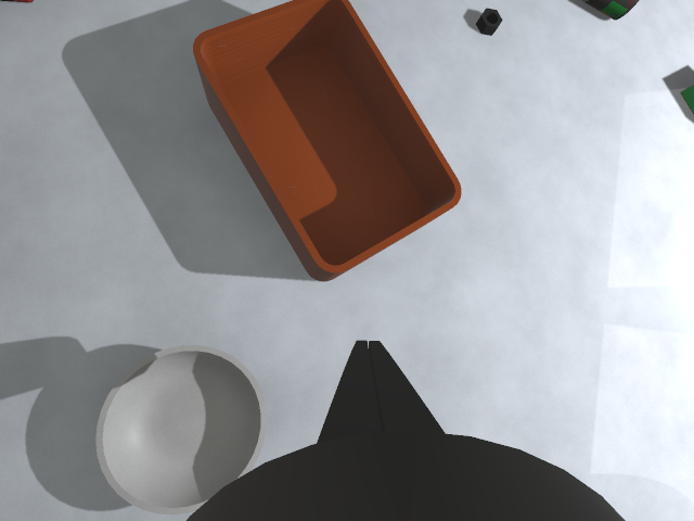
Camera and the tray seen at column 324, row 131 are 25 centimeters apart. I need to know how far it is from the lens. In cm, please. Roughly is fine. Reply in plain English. 25 centimeters from the camera.
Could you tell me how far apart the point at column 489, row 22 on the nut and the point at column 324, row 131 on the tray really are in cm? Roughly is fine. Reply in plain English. 18 centimeters
